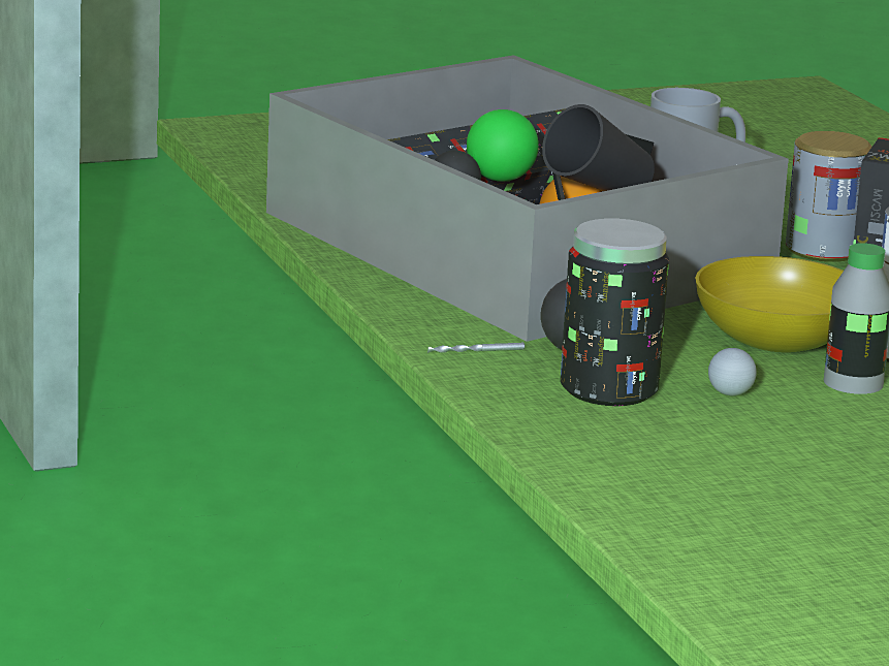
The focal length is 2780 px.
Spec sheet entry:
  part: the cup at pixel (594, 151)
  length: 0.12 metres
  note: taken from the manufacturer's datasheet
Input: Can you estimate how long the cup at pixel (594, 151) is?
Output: 0.12 metres
